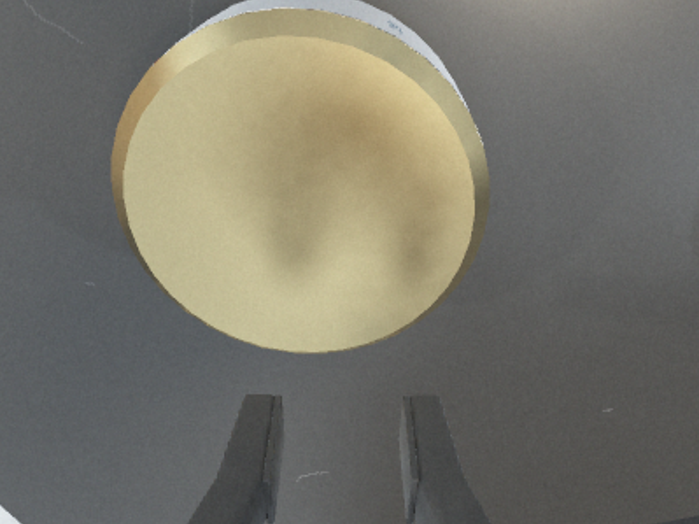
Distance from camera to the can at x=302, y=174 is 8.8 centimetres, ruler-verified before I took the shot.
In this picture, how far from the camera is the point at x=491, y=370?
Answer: approximately 14.3 centimetres
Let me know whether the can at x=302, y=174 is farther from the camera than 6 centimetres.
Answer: yes
